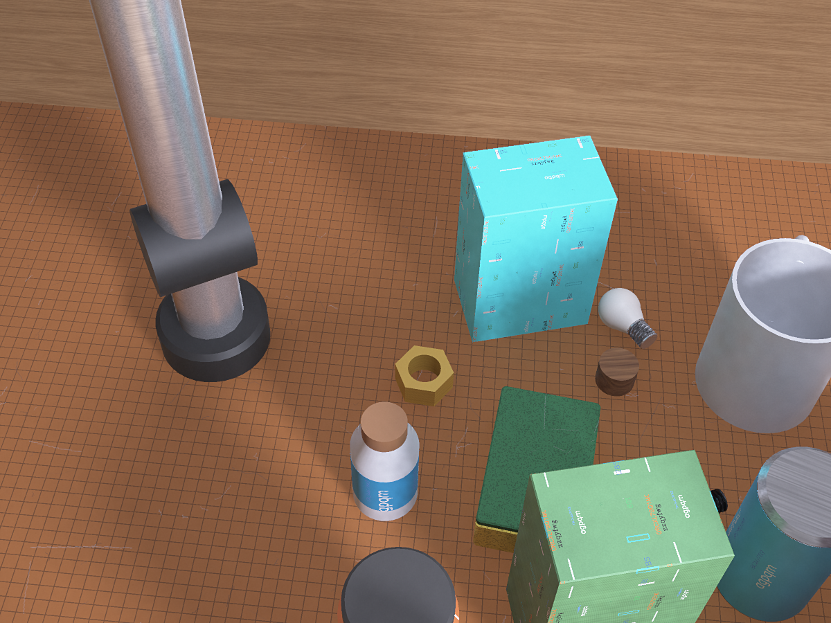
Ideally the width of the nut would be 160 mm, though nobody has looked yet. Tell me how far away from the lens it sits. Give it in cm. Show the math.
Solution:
Real size ≈ 4.3 cm
Endpoints: (395, 371), (453, 380)
Size in the image = √((453 − 395)² + (380 − 371)²) = 59 px
Focal length ≈ 1080 px
Distance from the camera = focal length × real size ÷ size in the image = 1080 × 4.3 ÷ 59 = 78.7 cm
